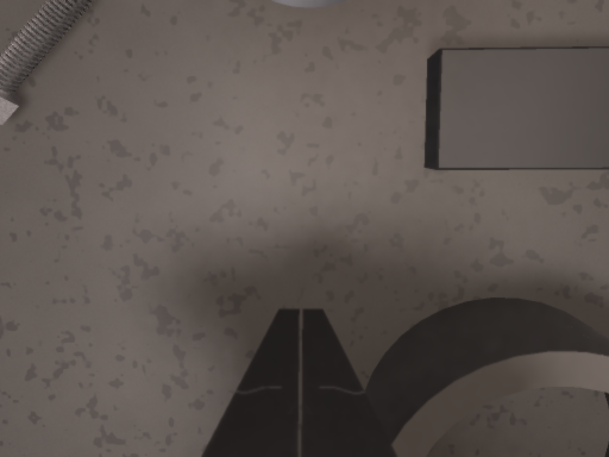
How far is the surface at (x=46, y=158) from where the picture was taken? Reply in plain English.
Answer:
About 0.179 m.
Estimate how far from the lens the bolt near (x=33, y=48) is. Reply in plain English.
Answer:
Close to 0.163 m.
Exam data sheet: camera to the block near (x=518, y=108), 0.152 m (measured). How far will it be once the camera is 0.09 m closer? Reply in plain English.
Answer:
That comes to 0.062 m.
